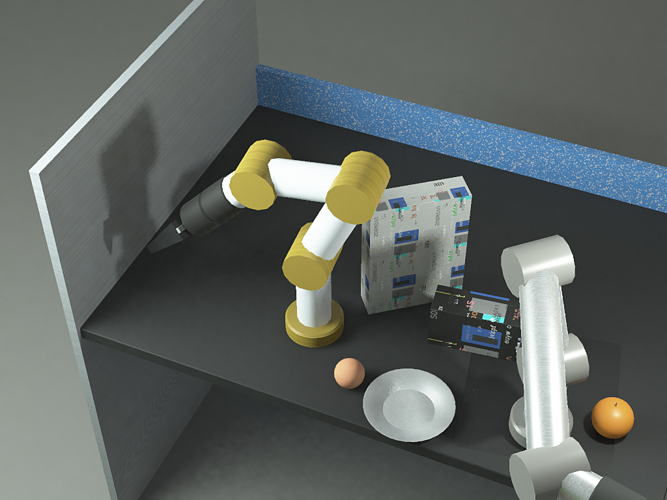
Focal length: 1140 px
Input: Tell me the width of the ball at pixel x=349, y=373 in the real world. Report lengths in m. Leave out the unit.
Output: 0.06
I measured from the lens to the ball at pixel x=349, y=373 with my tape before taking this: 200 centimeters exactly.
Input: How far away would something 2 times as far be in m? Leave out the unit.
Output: 4
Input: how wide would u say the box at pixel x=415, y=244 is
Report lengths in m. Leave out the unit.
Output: 0.2
